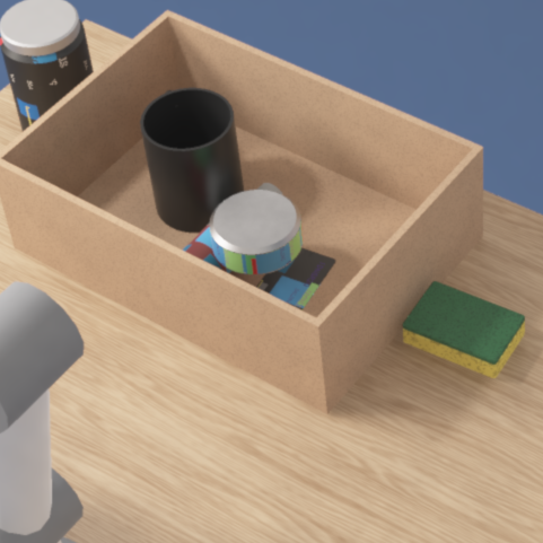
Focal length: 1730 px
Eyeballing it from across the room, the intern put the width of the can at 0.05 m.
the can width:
0.08 m
